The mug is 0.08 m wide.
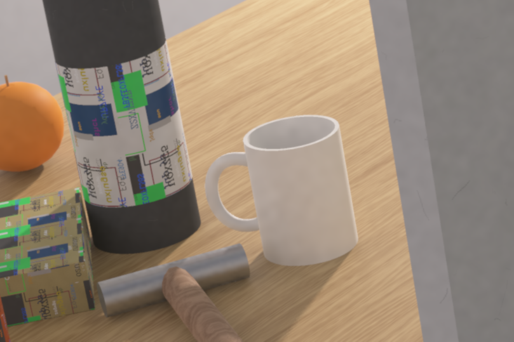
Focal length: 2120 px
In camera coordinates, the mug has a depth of 1.14 m.
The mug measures 0.08 m across.
